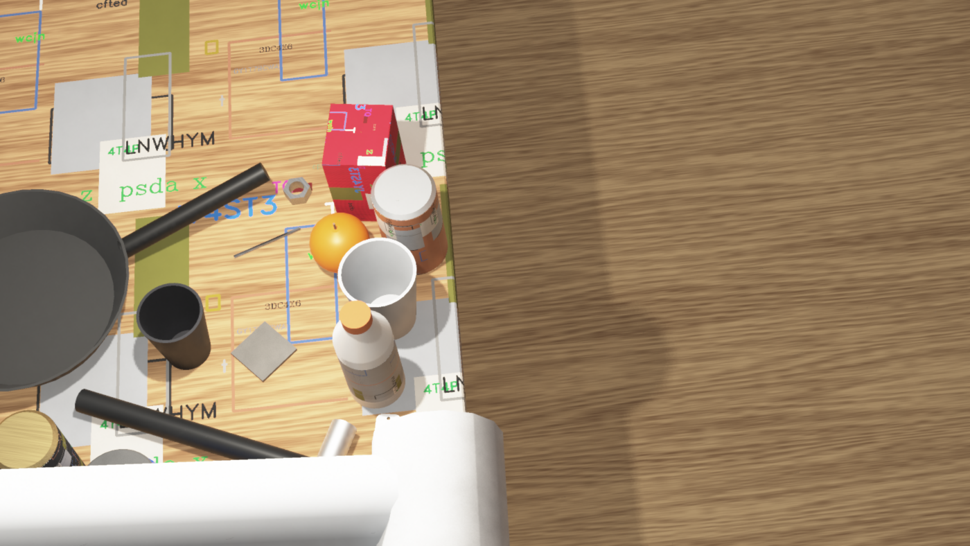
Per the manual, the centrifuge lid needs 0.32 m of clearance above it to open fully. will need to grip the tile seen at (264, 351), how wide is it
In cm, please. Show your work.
Distance ~ 184.2 cm
Endpoints: (247, 368), (280, 334)
Size in pixels = sqrt((280 - 247)**2 + (368 - 334)**2) = 47 px
Focal length ~ 1780 px
Physical size = distance * size in pixels / focal length = 184.2 * 47 / 1780 = 4.9 cm
